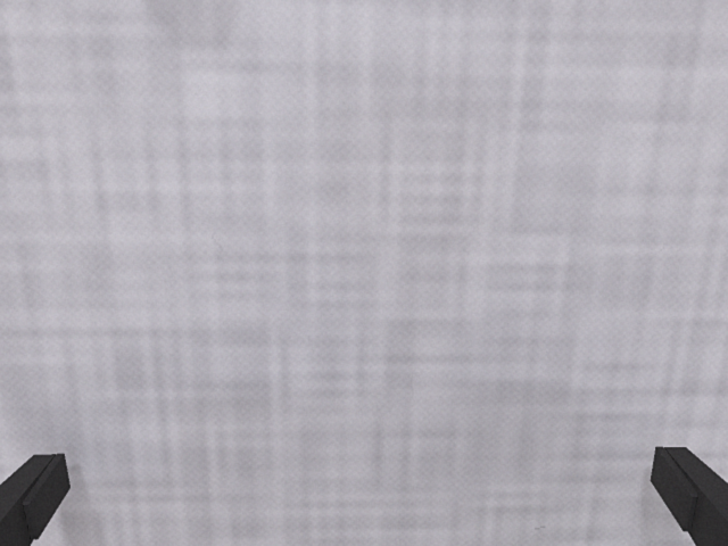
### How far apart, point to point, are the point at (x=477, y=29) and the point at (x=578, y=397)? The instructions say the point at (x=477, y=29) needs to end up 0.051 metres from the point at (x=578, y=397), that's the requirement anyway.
0.071 metres

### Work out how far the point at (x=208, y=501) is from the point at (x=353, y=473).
0.029 metres

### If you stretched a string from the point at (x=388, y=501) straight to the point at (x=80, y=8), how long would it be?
0.104 metres

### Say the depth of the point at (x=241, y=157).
0.114 metres

